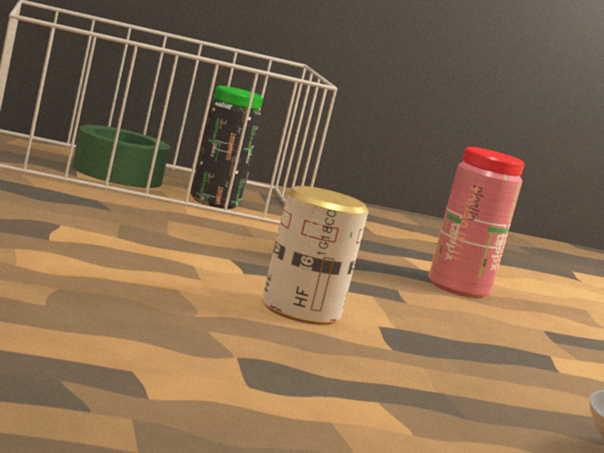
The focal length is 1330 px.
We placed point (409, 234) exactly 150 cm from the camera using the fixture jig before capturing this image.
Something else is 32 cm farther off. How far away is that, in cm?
That would be 182 cm.

